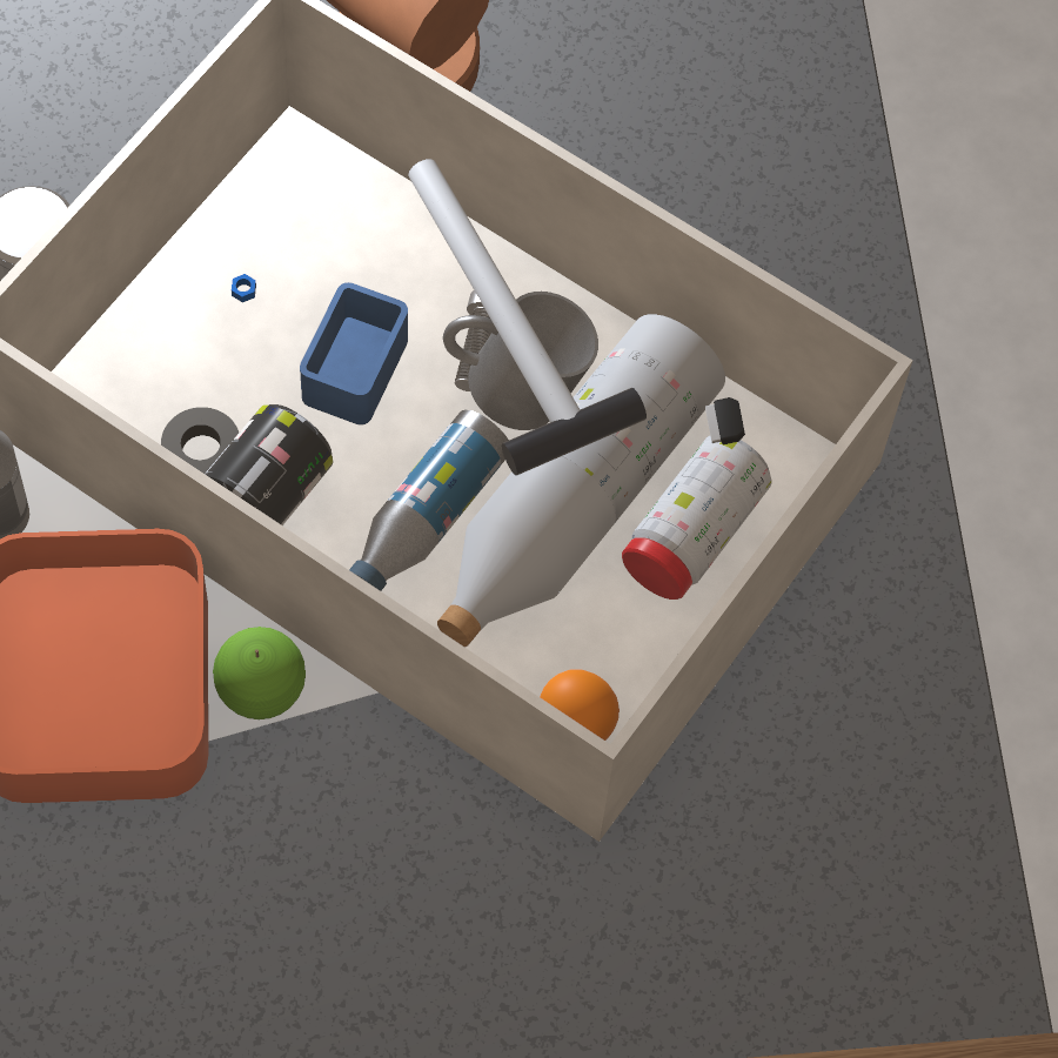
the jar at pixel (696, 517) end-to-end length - 0.14 m
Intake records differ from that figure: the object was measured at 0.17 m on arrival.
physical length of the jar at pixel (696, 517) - 0.17 m
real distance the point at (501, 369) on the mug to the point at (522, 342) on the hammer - 0.07 m
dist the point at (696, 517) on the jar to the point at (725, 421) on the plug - 0.1 m
